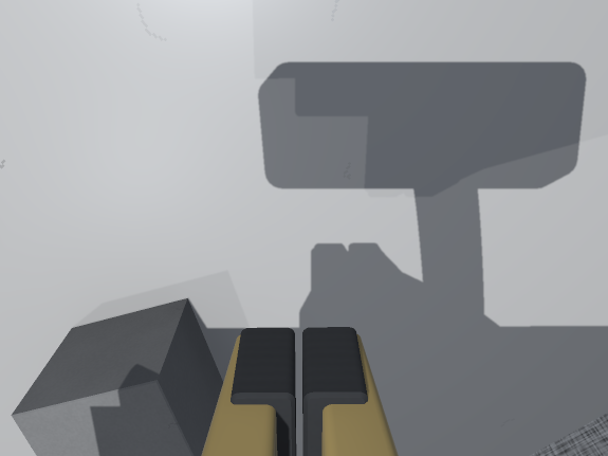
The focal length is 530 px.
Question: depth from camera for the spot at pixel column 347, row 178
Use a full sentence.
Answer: The distance between the lens and the spot at pixel column 347, row 178 is 15 cm.

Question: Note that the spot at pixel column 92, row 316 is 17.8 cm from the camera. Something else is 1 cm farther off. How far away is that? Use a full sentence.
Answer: That comes to 18.8 cm.

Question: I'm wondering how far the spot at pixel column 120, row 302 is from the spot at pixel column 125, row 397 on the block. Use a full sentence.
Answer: From the spot at pixel column 125, row 397 on the block to the spot at pixel column 120, row 302 it is 4.4 cm.

